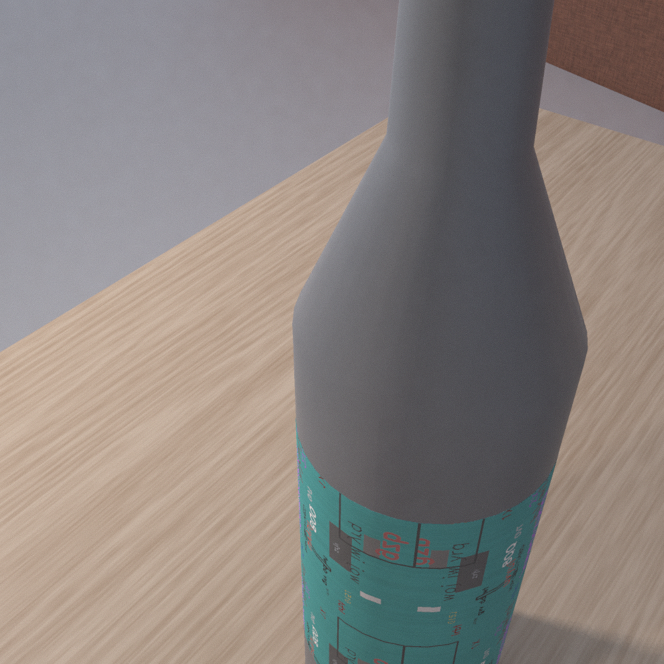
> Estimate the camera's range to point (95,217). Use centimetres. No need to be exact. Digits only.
231
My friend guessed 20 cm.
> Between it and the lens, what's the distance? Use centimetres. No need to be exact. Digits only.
231
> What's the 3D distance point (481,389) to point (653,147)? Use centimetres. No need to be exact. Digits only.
57
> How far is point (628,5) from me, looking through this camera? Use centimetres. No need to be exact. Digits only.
279
